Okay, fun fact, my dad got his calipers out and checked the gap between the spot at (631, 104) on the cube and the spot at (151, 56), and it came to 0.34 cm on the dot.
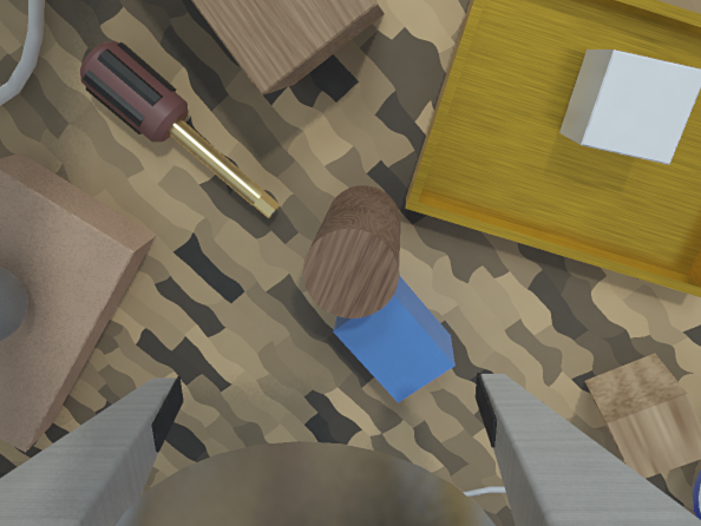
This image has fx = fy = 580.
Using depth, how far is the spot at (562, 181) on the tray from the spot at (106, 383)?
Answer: 28 cm.
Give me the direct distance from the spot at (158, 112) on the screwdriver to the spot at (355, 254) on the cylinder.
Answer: 11.5 cm.
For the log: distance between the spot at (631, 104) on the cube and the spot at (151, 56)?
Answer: About 21.5 cm, going by the photo. Is 0.34 cm a typo?
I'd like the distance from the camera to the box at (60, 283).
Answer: 29.7 cm.
